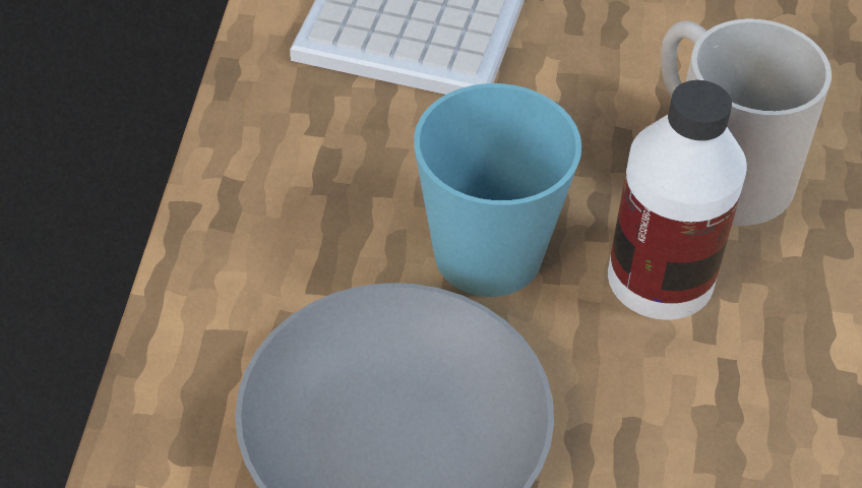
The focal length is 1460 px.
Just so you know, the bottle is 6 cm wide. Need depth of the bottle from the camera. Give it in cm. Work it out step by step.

Physical span = 6.0 cm (from the question)
Edges: (623, 185), (734, 213)
Apparent span = √((734 − 623)² + (213 − 185)²) = 114 px
Distance = focal length × physical span / apparent span = 1460 × 6.0 / 114 = 76.8 cm
